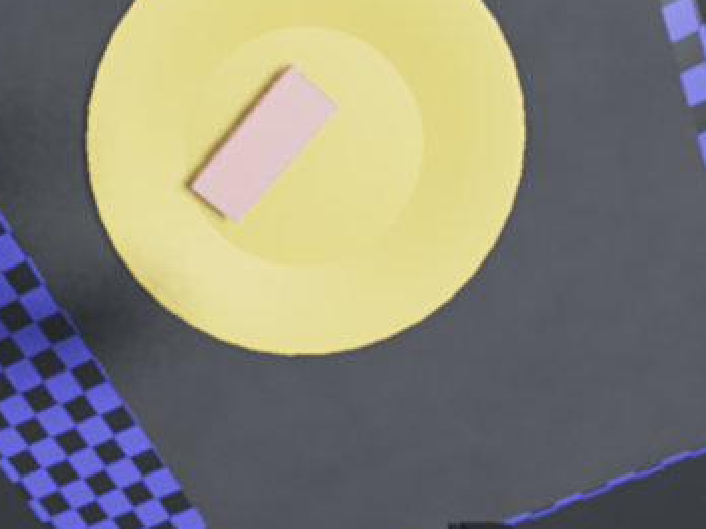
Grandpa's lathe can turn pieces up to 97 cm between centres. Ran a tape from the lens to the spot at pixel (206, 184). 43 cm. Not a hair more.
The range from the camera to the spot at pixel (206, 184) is 43 cm.
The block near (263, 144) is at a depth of 43 cm.
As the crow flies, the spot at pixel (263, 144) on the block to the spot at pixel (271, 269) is 10 cm.
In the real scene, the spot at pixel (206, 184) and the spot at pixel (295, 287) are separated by 11 cm, point to point.
